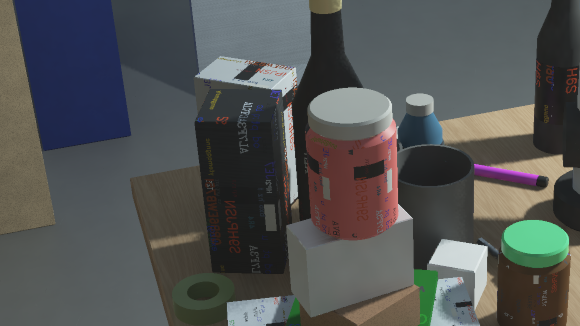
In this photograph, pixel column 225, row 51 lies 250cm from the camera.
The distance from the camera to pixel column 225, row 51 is 250cm.
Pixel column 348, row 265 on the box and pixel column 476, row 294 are 19cm apart.
